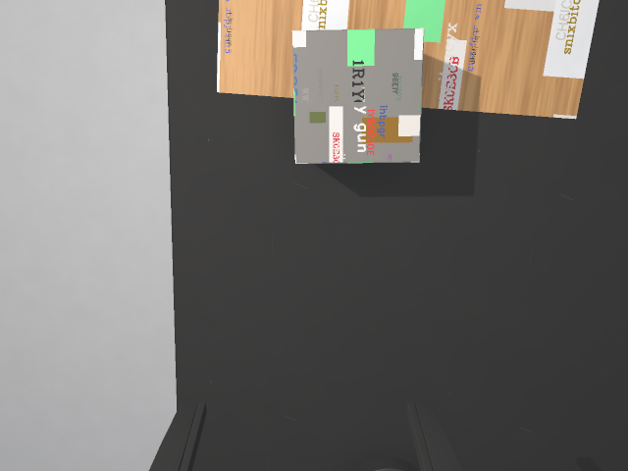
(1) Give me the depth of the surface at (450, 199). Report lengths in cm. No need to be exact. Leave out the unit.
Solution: 45
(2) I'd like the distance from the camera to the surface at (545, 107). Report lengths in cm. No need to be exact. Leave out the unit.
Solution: 43
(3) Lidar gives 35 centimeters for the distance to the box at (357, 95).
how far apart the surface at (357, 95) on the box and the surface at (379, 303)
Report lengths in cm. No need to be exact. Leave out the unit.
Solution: 21
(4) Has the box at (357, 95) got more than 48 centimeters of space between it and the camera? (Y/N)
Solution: N.
